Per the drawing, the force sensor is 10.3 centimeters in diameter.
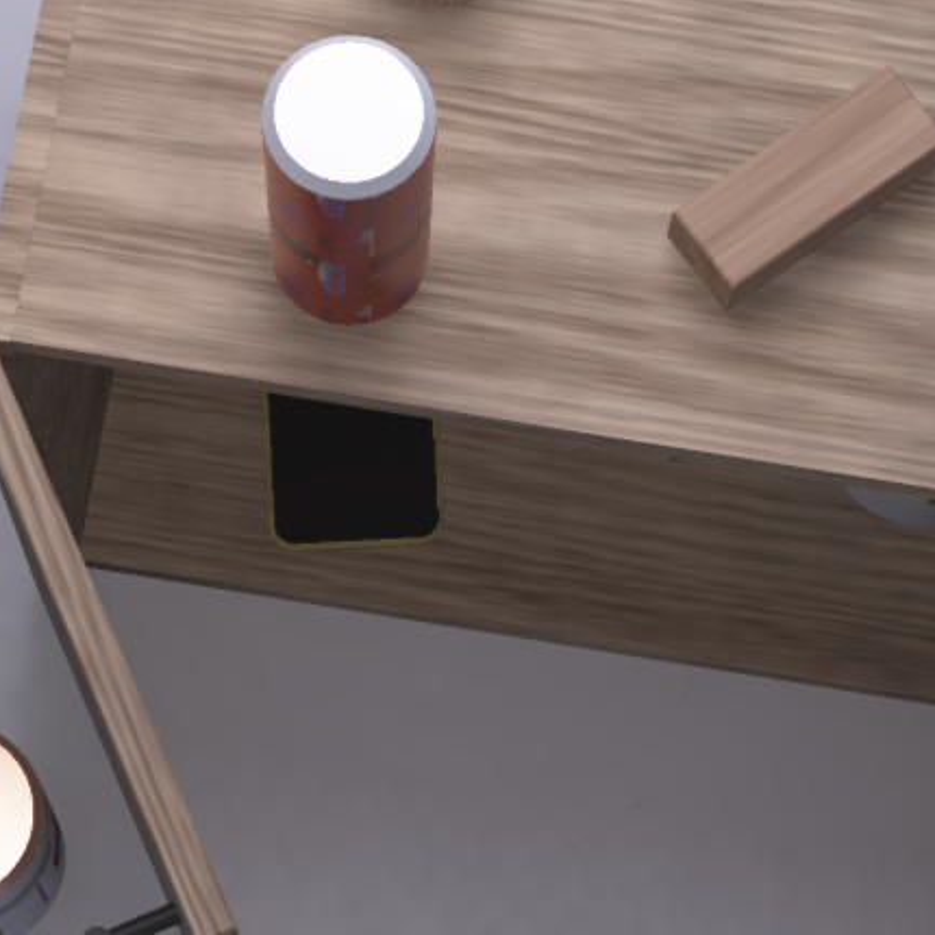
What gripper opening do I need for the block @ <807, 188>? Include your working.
Depth ≈ 120.7 cm
Endpoints: (776, 142), (838, 232)
Apparent size = √((838 - 776)² + (232 - 142)²) = 109 px
Focal length ≈ 3620 px
Physical size = depth · apparent size / focal length = 120.7 · 109 / 3620 = 3.6 cm
